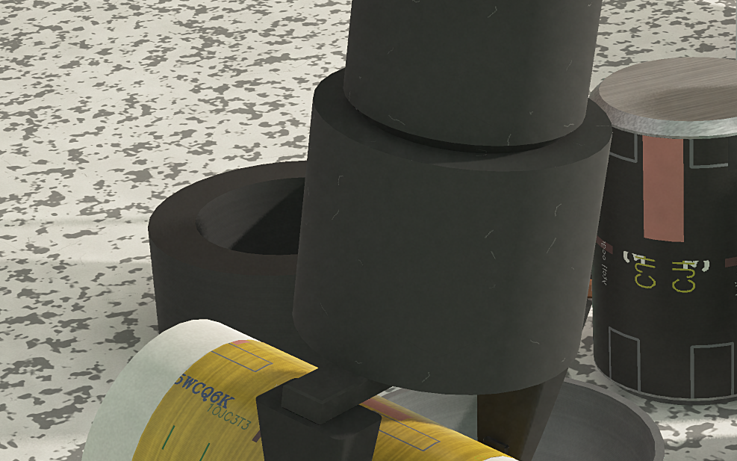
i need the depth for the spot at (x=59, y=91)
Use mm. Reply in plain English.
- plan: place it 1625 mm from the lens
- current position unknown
Close to 1195 mm.
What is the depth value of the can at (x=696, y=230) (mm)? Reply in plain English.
About 813 mm.
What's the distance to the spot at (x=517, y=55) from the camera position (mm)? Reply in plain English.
Somewhere near 480 mm.
